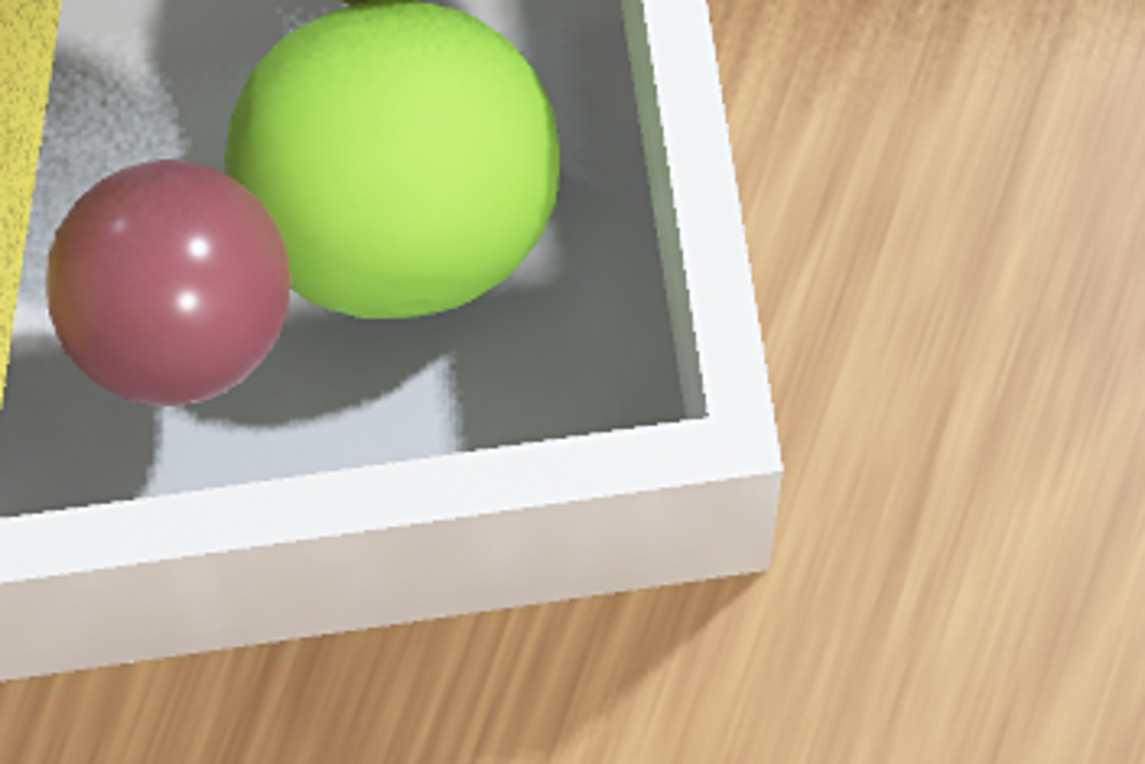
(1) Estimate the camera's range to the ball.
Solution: It's roughly 833 mm from the lens.
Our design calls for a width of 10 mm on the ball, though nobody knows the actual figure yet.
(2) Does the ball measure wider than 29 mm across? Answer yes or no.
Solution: yes
